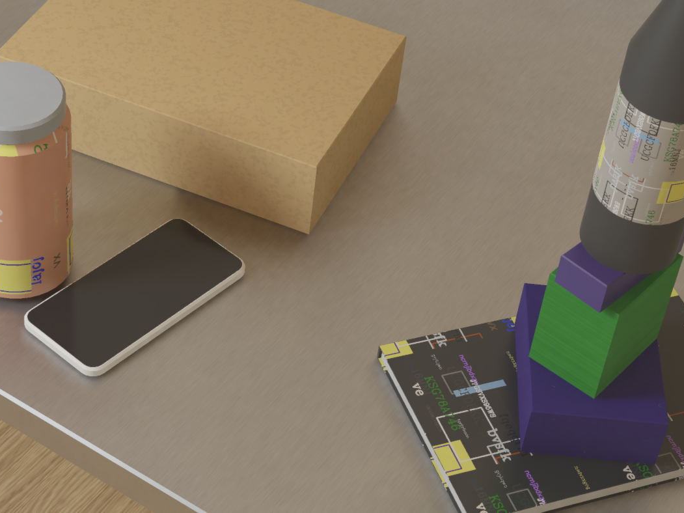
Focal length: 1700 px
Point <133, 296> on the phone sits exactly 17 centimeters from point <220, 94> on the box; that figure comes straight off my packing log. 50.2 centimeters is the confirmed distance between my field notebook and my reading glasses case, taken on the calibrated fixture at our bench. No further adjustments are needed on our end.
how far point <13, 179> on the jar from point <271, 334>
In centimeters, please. It comes to 20.2 centimetres.
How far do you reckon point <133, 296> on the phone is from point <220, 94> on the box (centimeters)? 17 centimetres
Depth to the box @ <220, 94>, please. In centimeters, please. Depth: 121.8 centimetres.
